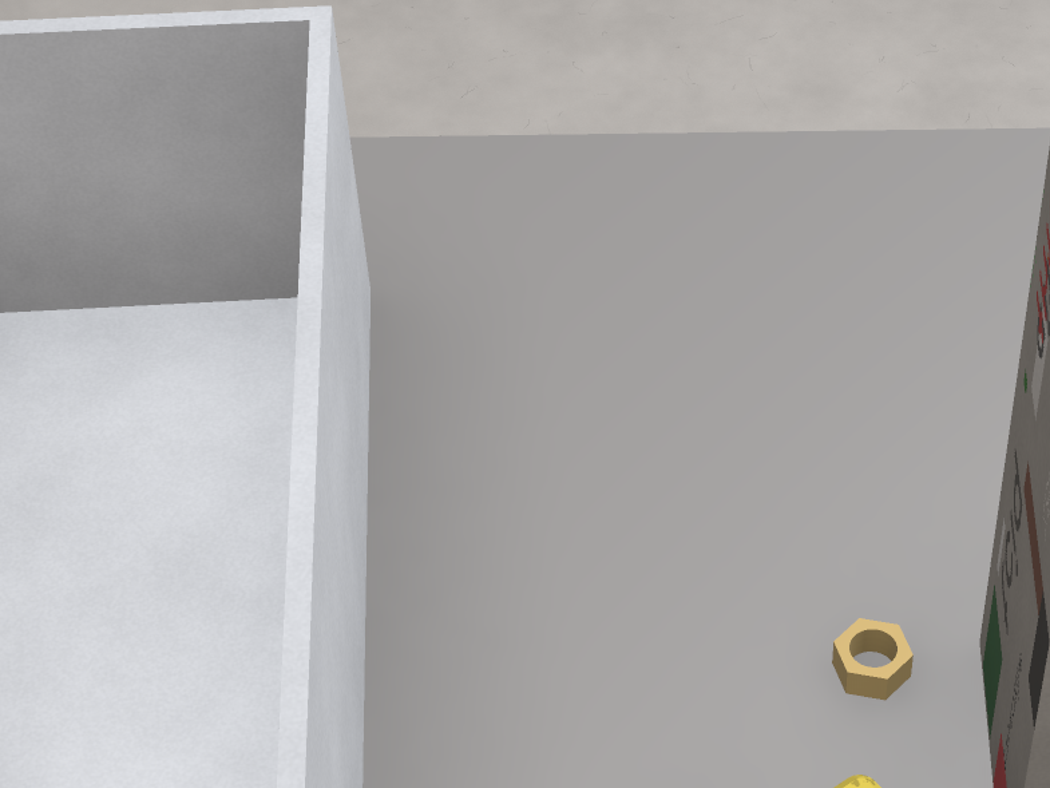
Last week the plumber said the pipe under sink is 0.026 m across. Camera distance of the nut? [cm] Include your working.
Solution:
True size ≈ 1.4 cm
Endpoints: (833, 652), (911, 665)
Apparent size = √((911 - 833)² + (665 - 652)²) = 79 px
Focal length ≈ 2500 px
Distance = focal length × true size / apparent size = 2500 × 1.4 / 79 = 44.3 cm
